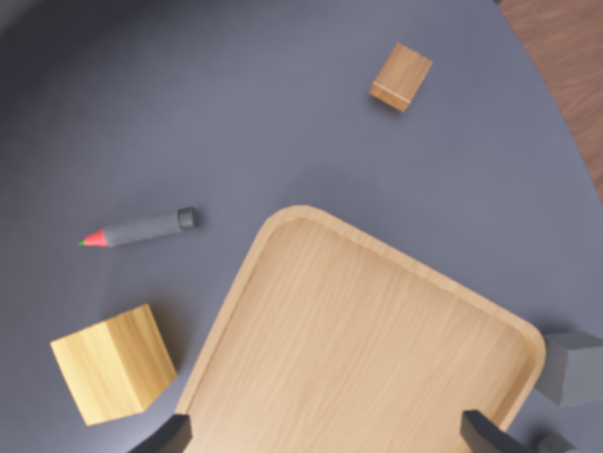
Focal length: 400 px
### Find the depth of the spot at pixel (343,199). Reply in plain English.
That's 277 mm.

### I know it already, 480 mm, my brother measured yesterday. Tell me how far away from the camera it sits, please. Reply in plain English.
Using the given value, 480 mm.

